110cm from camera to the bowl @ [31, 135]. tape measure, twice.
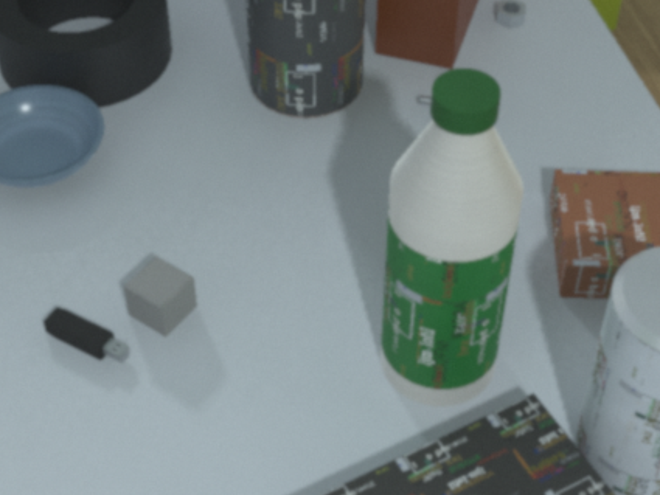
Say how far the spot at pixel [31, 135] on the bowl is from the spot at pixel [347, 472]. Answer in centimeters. It comes to 41.8cm.
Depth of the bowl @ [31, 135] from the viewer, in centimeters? 110cm.
